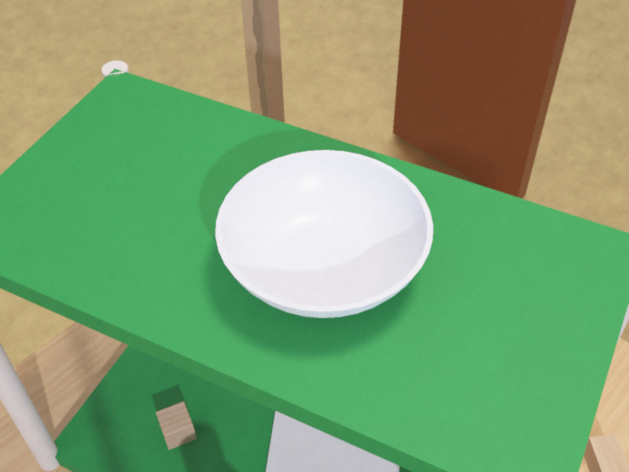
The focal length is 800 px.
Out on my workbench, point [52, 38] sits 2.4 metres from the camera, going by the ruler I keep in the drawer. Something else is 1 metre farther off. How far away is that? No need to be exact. 3.4 metres
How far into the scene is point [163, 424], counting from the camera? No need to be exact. 0.67 metres
